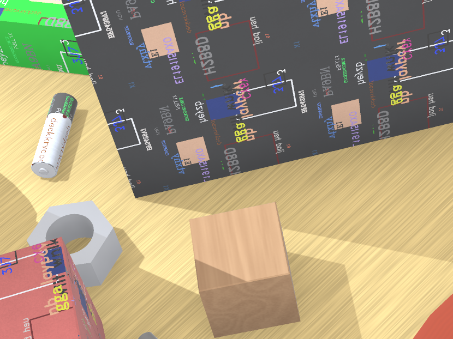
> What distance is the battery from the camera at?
roughly 627 mm
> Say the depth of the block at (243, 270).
roughly 515 mm
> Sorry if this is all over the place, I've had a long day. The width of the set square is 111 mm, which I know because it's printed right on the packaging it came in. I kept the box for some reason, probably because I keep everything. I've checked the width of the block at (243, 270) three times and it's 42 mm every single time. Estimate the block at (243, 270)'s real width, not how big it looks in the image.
42 mm
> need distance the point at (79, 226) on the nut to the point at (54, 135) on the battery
roughly 64 mm
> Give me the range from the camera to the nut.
roughly 597 mm
